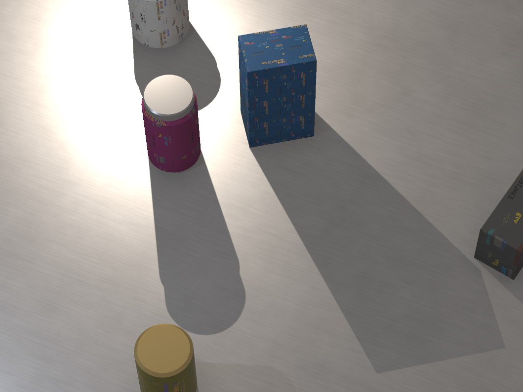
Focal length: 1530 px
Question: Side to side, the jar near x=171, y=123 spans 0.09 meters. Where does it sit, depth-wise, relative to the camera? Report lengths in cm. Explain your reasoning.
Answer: Physical span ~ 9.0 cm (as stated)
Edge pixels: (144, 126), (198, 120)
Span in pixels = sqrt((198 - 144)**2 + (126 - 120)**2) = 54 px
Depth = focal length * physical span / span in pixels = 1530 * 9.0 / 54 = 255.0 cm
